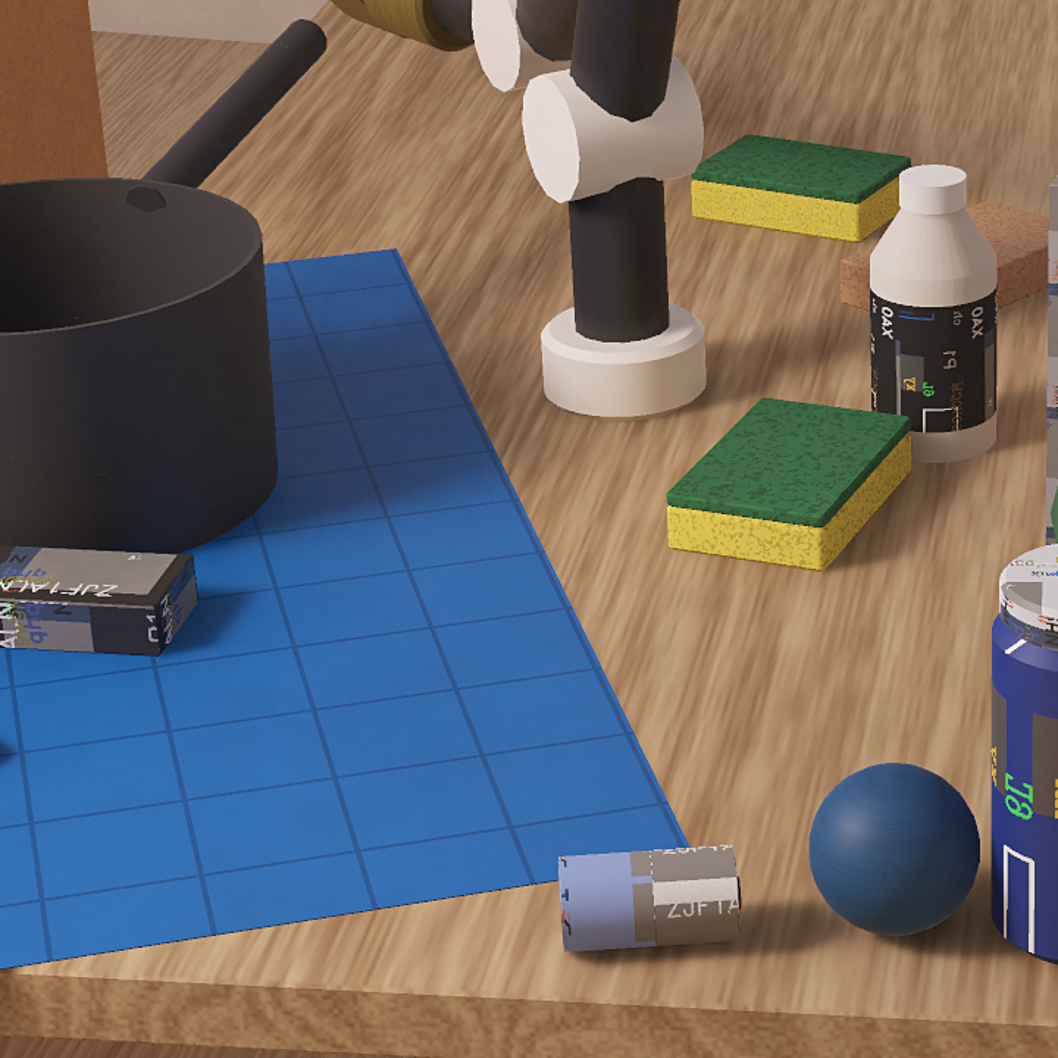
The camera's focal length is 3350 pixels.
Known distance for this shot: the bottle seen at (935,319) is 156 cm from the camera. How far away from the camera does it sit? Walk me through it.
Depth = 156.0 cm (your figure)
There's nothing to calculate: the depth is 156.0 cm.
